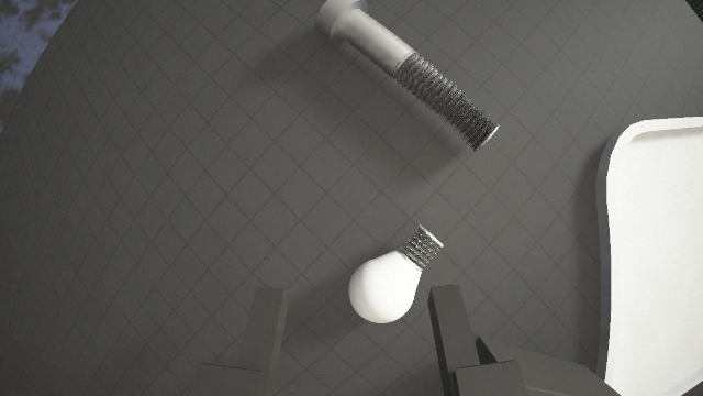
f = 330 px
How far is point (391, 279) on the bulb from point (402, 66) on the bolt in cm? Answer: Around 10.5 centimeters.
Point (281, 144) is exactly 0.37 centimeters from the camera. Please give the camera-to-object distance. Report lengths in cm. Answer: It looks closer to 18.4 centimeters, so I'd double-check that 0.37 centimeters.
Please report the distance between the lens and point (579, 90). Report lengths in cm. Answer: Depth: 16.8 centimeters.
